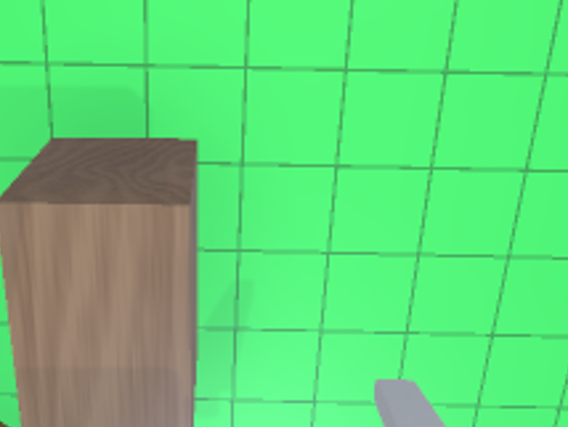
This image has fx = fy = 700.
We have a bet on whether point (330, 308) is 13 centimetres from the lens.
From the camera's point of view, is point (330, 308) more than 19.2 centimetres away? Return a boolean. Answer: true
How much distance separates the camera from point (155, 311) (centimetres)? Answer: roughly 18.9 centimetres
